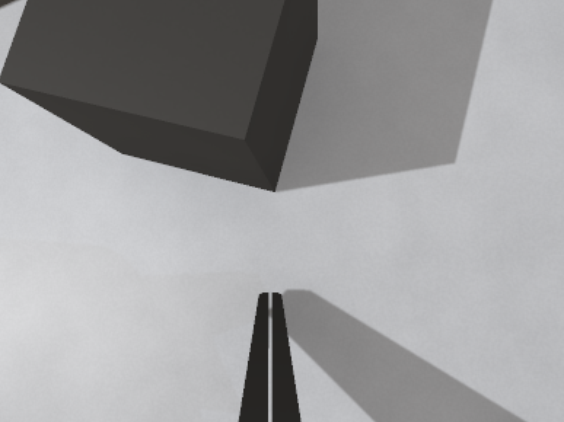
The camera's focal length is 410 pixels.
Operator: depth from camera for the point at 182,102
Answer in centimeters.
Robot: I'd estimate 7.6 cm.
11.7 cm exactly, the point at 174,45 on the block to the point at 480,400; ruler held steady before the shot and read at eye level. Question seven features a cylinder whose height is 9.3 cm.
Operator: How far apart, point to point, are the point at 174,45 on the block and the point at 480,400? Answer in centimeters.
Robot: I get 11.7 cm.
